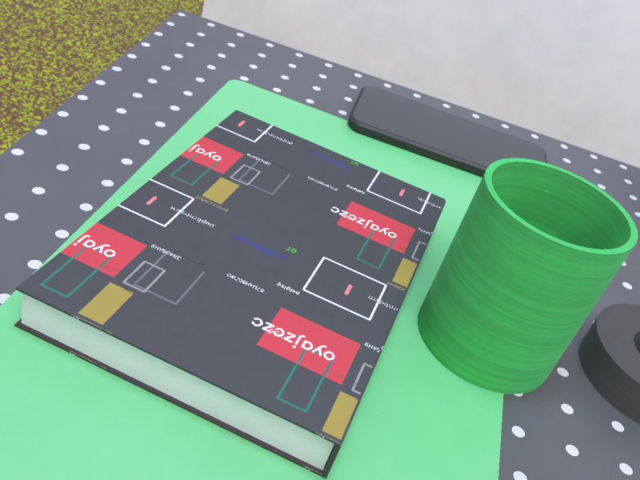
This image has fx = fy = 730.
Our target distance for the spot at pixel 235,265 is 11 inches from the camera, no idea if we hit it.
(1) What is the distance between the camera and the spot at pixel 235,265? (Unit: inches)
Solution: 12.5 inches
